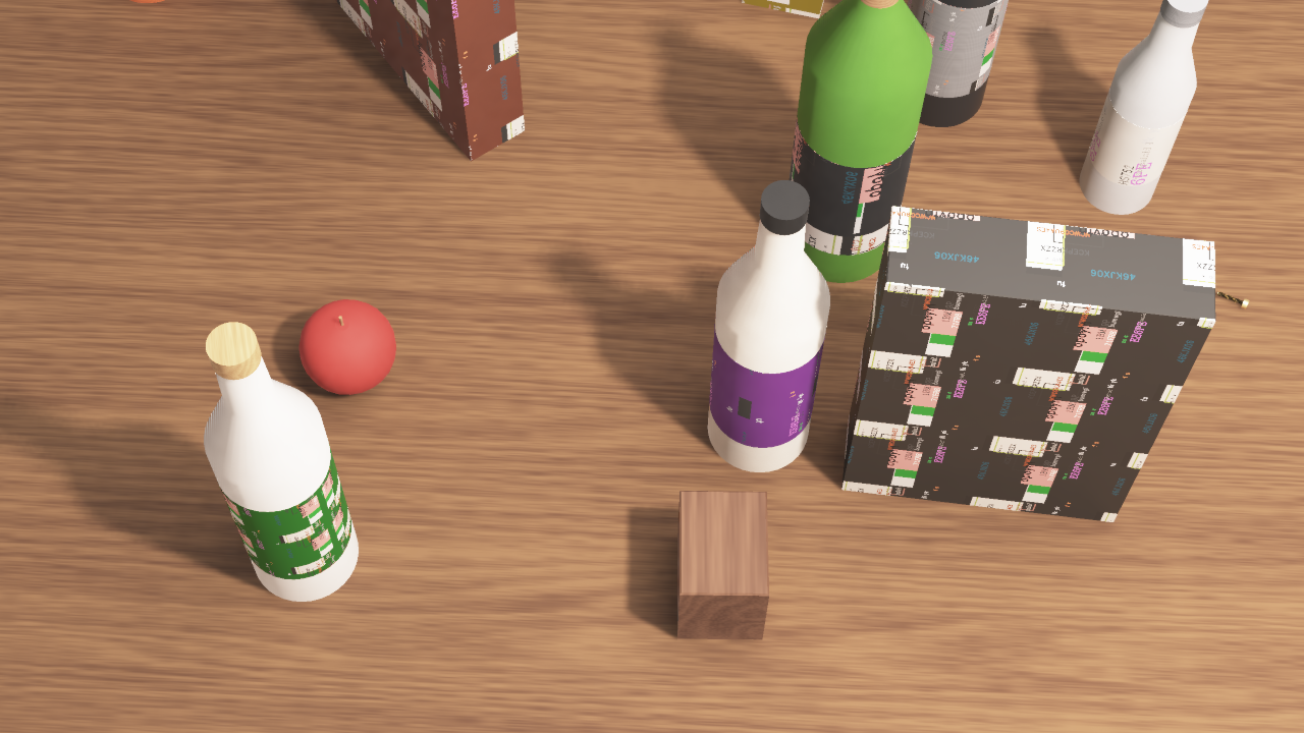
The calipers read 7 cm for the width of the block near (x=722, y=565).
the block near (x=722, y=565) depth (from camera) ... 151 cm
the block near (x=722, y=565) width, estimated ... 7 cm
